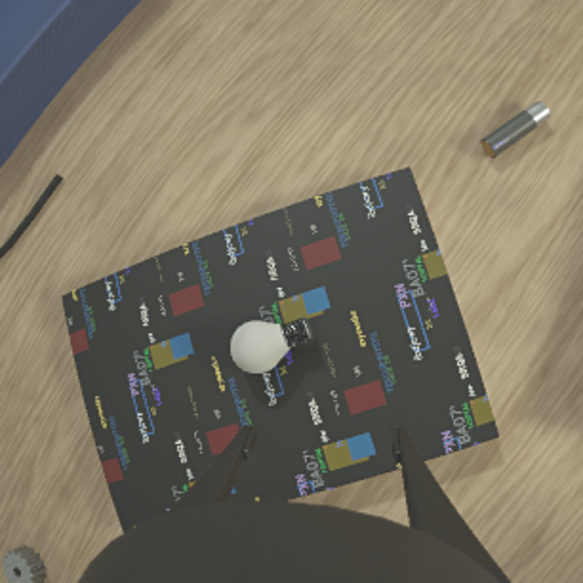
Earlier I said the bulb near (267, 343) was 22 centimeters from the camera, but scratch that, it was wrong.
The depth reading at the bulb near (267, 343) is 28 centimeters.
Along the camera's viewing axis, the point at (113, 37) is 40 centimeters out.
